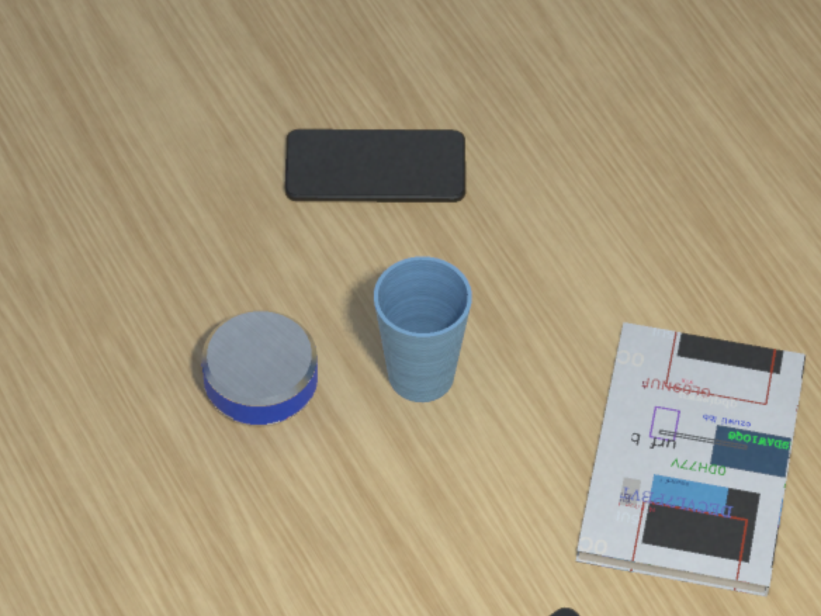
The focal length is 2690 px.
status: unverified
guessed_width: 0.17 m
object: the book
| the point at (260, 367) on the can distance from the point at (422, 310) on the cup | 0.13 m |
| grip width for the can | 0.08 m |
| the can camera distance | 1.97 m |
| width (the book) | 0.14 m |
